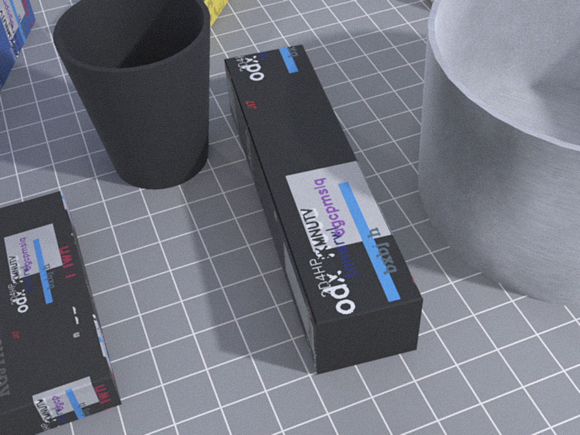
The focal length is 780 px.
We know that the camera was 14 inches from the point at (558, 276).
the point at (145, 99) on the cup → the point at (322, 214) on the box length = 4 inches
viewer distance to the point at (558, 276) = 14 inches
